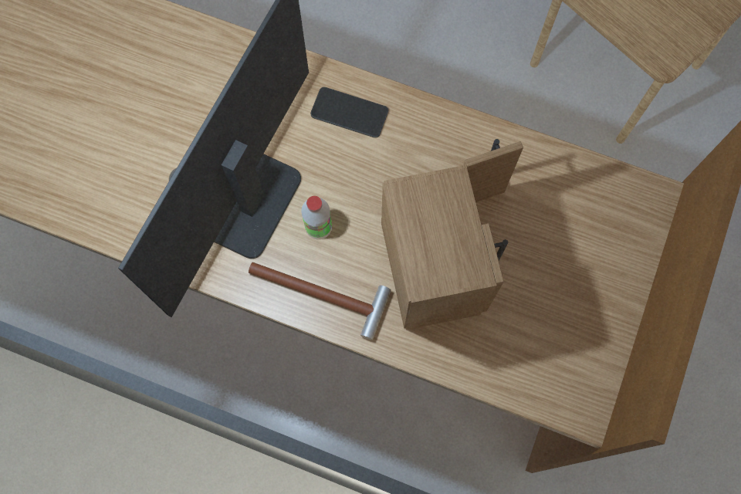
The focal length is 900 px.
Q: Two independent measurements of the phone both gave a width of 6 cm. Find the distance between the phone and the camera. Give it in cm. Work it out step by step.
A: Real size: about 6.0 cm (as stated)
Edge pixels: (344, 127), (354, 96)
Size in pixels = sqrt((354 - 344)^2 + (127 - 96)^2) = 33 px
Distance from the camera = focal length * real size / size in pixels = 900 * 6.0 / 33 = 163.6 cm
